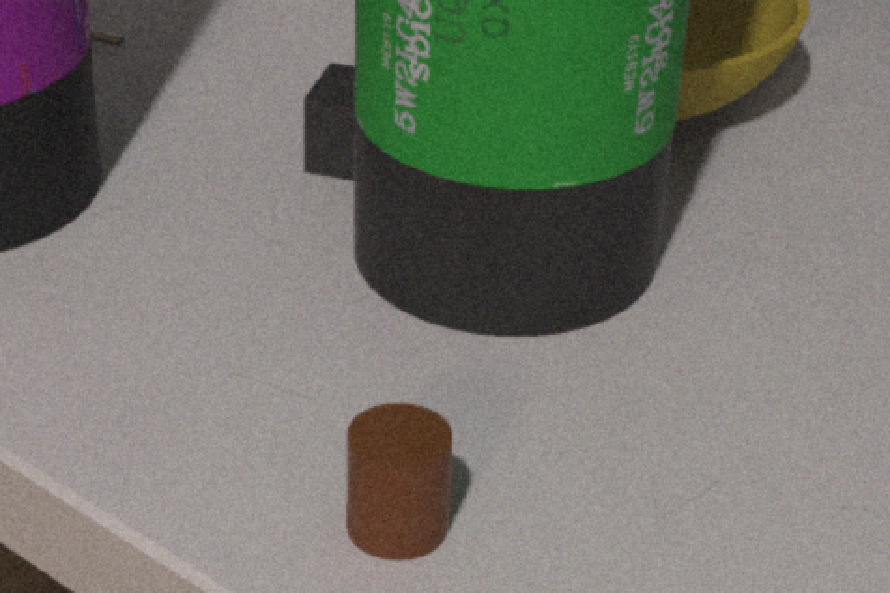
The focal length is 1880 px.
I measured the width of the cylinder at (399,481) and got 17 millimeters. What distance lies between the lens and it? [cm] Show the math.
Actual size ≈ 1.7 cm (from the question)
Endpoints: (346, 481), (449, 481)
Size in pixels = 449 - 346 = 103 px
Depth = focal length × actual size / size in pixels = 1880 × 1.7 / 103 = 31.0 cm
